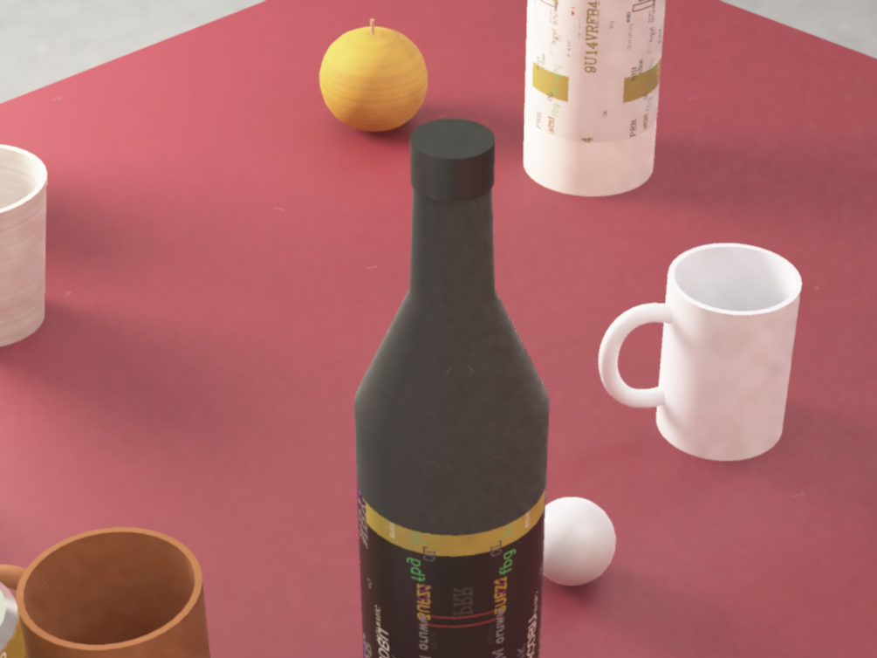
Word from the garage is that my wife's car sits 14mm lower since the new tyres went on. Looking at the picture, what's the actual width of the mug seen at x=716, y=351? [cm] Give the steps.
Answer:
Depth ≈ 97.4 cm
Endpoints: (605, 335), (791, 360)
Size in pixels = √((791 − 605)² + (360 − 335)²) = 188 px
Focal length ≈ 1860 px
True size = depth × size in pixels / focal length = 97.4 × 188 / 1860 = 9.8 cm
